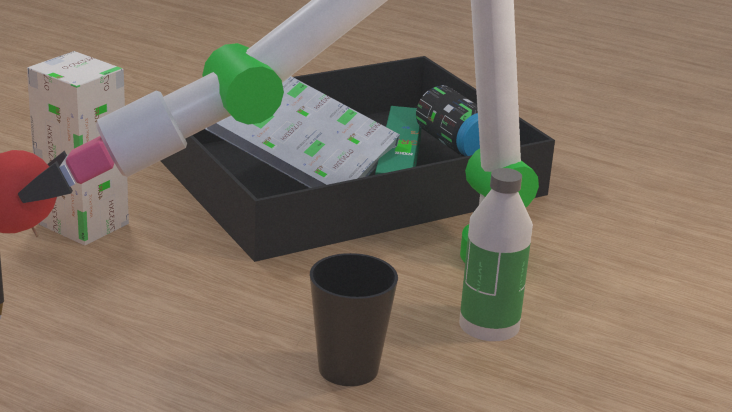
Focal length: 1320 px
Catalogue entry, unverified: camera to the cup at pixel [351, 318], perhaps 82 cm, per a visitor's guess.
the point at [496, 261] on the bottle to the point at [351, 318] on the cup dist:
17.2 cm
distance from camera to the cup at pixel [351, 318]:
120 cm
